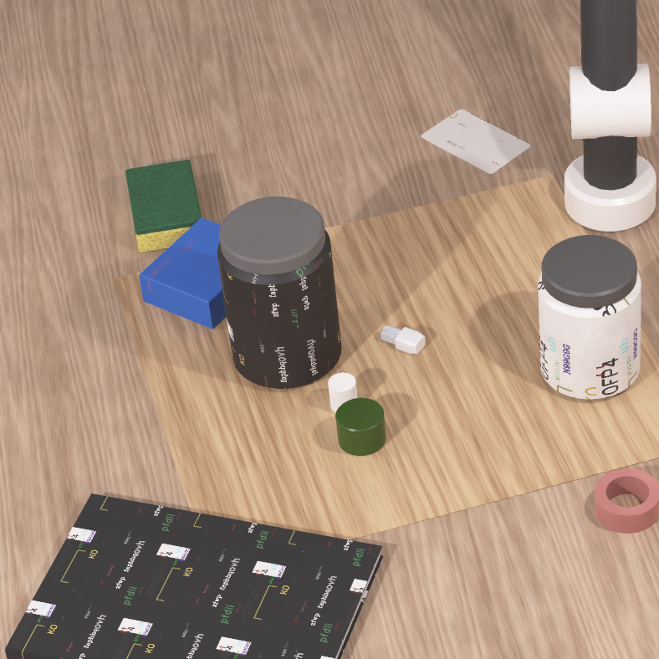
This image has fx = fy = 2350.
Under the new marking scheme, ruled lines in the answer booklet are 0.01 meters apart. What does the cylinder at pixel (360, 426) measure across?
0.04 meters
